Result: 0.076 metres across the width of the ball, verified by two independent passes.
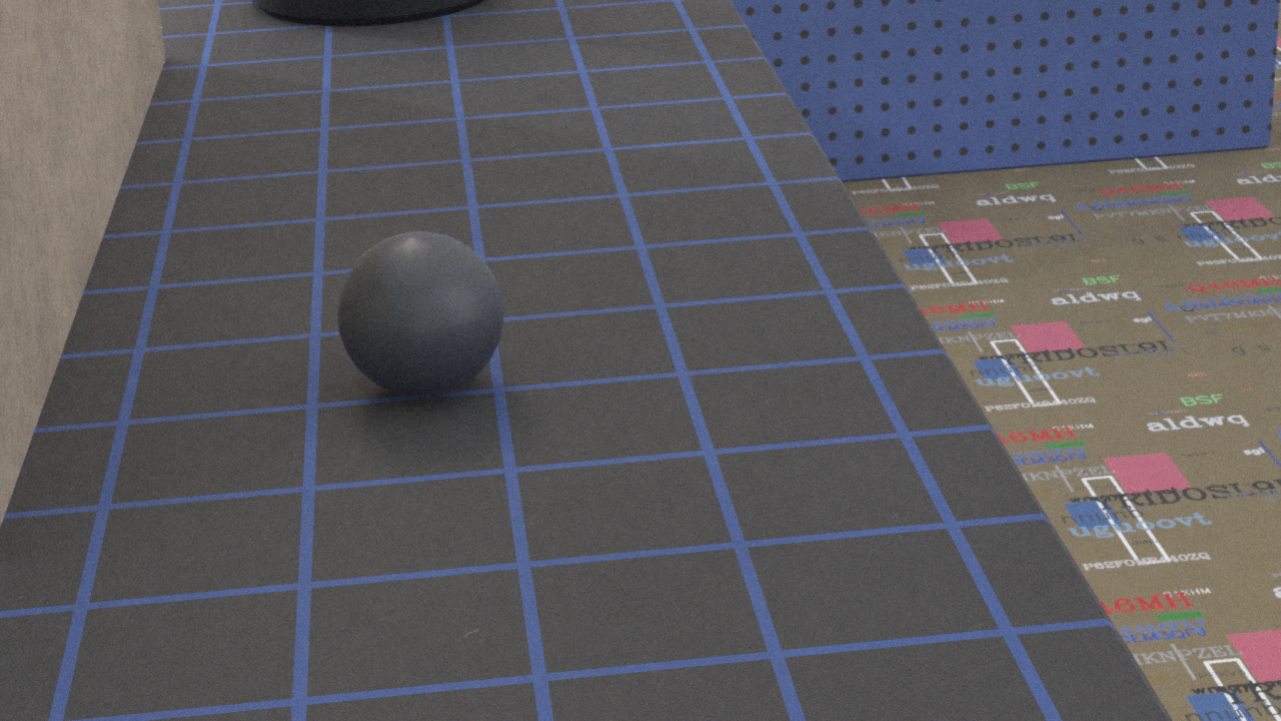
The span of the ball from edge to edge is 0.076 metres.
